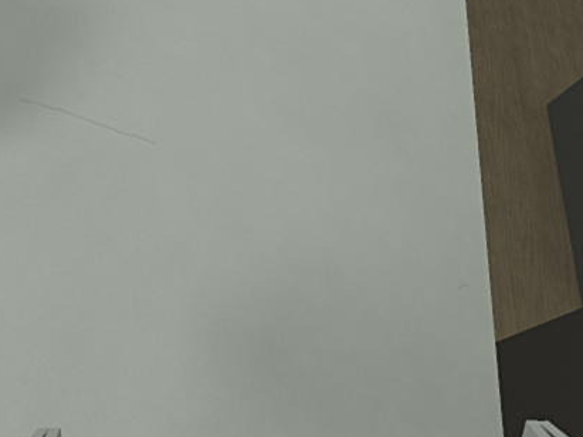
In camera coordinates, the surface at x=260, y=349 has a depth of 142 mm.
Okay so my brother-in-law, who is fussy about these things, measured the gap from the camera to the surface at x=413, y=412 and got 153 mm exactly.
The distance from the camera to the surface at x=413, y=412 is 153 mm.
